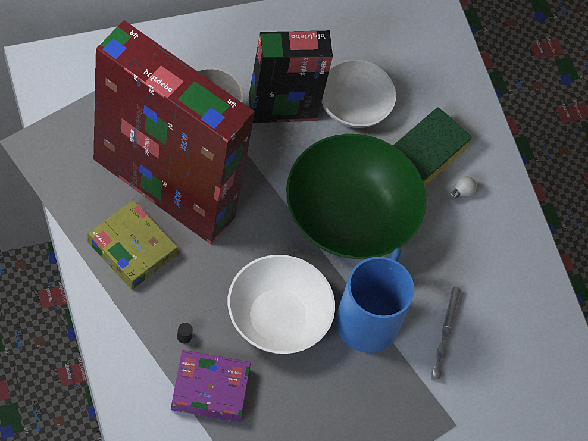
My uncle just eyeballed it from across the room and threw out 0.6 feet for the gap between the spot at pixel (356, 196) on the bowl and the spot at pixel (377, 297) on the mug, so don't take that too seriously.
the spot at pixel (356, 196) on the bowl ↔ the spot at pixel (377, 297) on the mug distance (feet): 0.5
